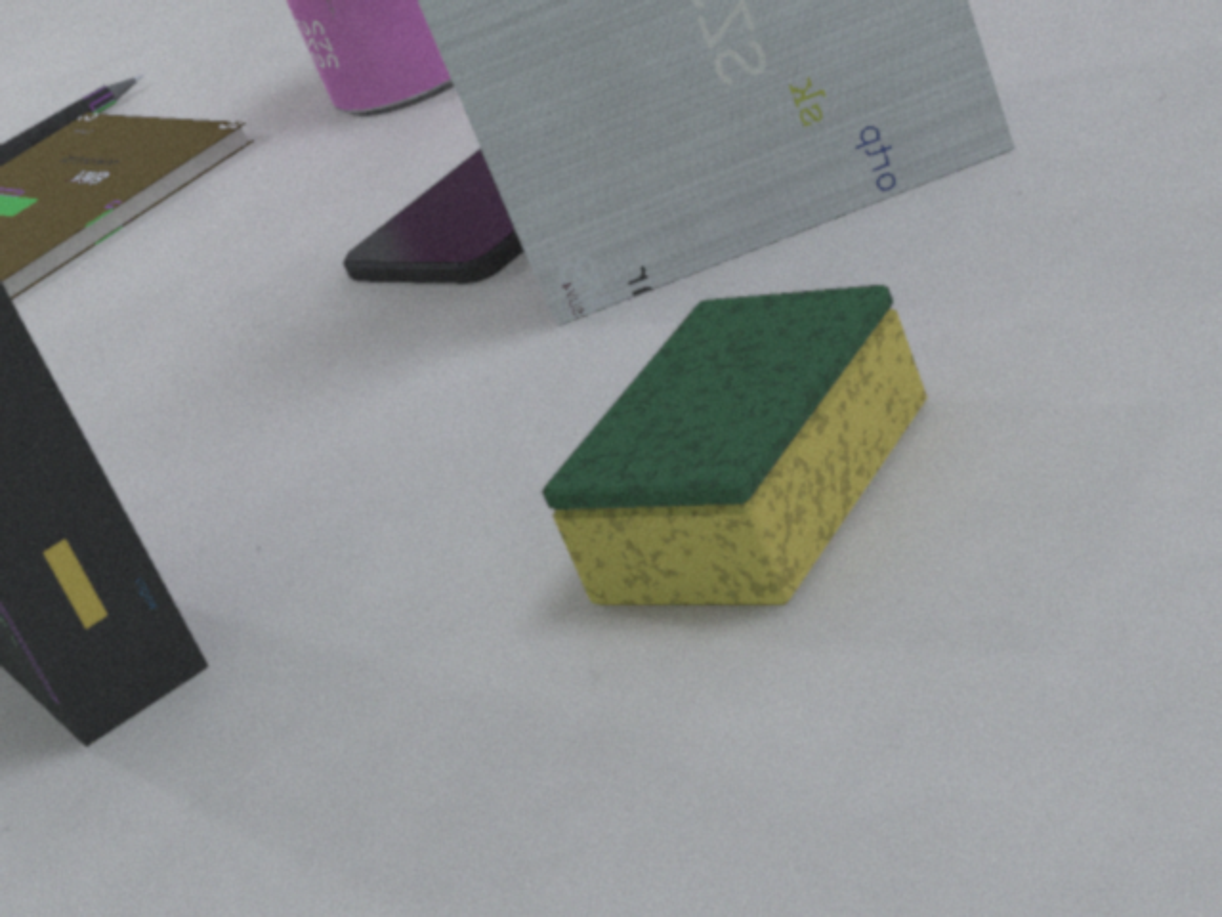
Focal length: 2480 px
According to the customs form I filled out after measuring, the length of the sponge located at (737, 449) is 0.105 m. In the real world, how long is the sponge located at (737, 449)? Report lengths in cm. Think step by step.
Real size ~ 10.5 cm (your figure)
Answer: 10.5 cm
